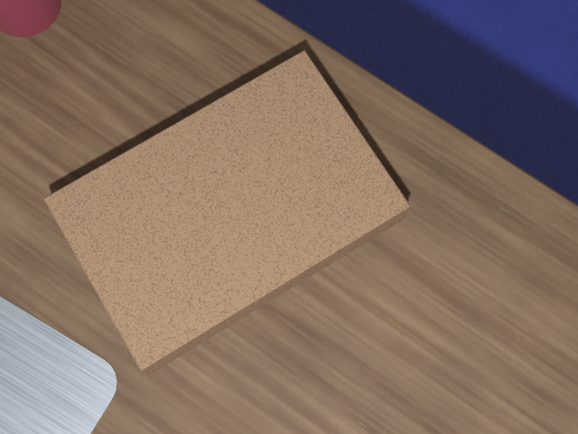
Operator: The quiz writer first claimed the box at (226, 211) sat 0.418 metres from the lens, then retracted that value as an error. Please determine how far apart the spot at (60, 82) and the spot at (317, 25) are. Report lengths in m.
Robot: Approx. 0.76 metres.
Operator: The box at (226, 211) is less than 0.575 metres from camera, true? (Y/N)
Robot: Y.
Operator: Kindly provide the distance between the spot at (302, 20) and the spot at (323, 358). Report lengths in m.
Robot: Approx. 0.841 metres.
